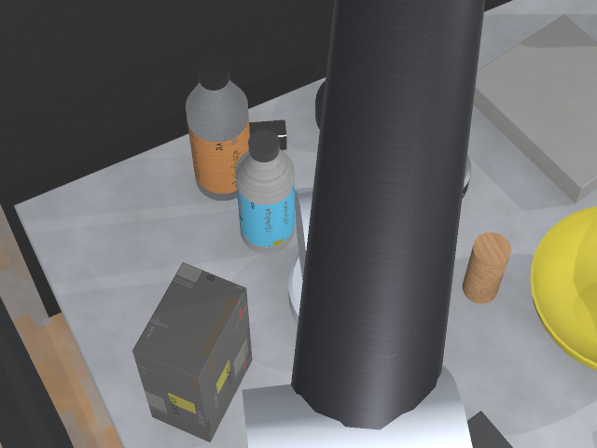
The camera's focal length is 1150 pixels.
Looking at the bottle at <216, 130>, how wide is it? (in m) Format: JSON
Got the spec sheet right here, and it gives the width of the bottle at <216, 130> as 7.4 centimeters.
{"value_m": 0.074}
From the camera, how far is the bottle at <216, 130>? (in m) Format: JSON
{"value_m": 1.374}
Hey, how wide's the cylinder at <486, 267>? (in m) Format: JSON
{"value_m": 0.043}
